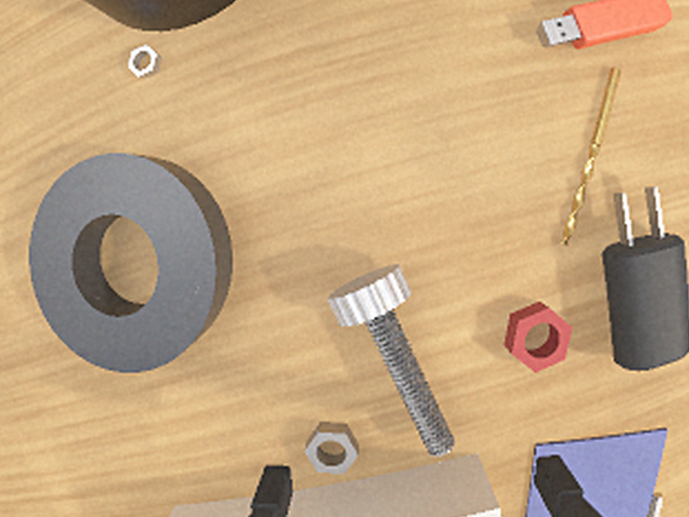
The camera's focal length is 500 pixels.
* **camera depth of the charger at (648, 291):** 13.5 cm
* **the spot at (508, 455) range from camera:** 16.7 cm
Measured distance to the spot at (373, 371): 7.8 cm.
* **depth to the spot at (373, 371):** 7.8 cm
